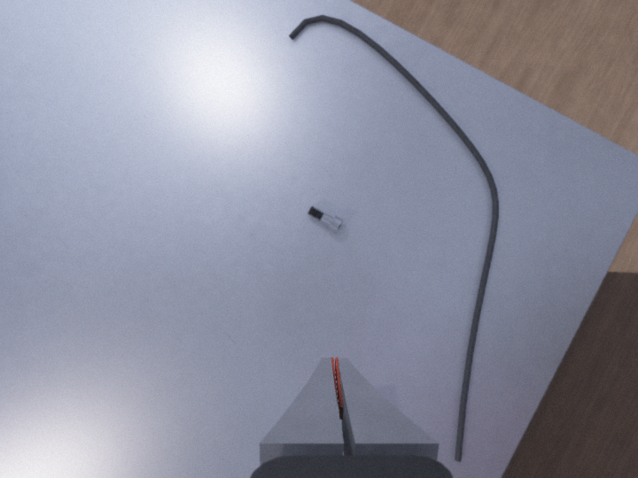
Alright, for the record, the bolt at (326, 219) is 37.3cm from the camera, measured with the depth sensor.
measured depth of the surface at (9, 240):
38.4cm.
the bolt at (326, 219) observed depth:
37.3cm.
